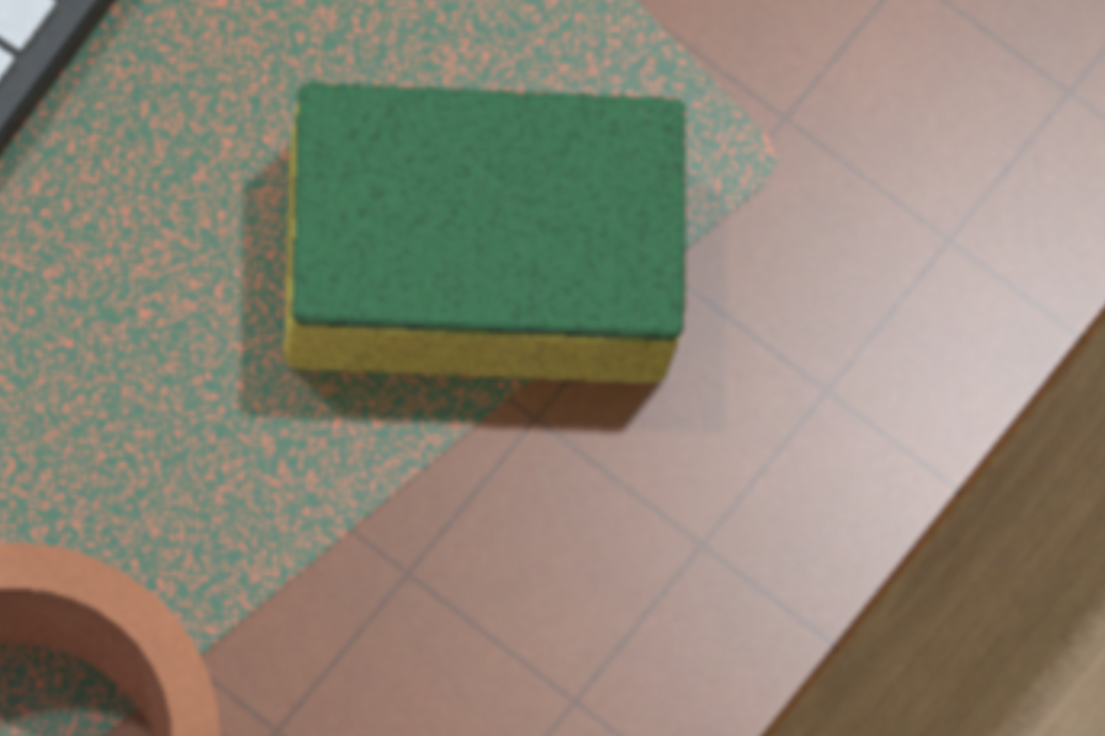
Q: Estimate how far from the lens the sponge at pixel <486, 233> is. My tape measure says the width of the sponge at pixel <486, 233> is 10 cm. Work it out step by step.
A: Real size ≈ 10.0 cm, as given
Edges: (290, 224), (682, 240)
Size in the image = √((682 − 290)² + (240 − 224)²) = 392 px
Focal length ≈ 5640 px
Depth = focal length × real size ÷ size in the image = 5640 × 10.0 ÷ 392 = 143.9 cm
